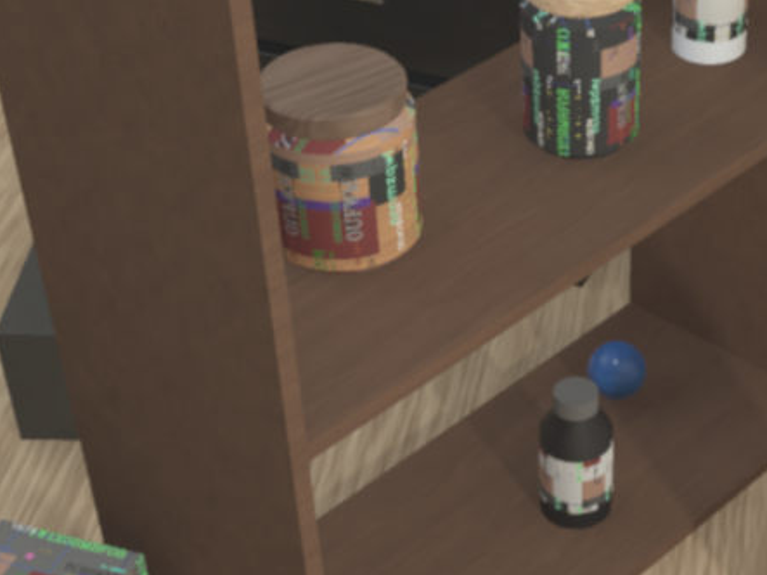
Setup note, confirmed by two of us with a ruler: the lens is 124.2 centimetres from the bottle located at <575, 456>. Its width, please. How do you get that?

Distance from the camera ≈ 124.2 cm (as stated)
Edges: (539, 453), (612, 453)
Size in the image = 612 - 539 = 73 px
Focal length ≈ 1860 px
True size = distance from the camera × size in the image / focal length = 124.2 × 73 / 1860 = 4.9 cm
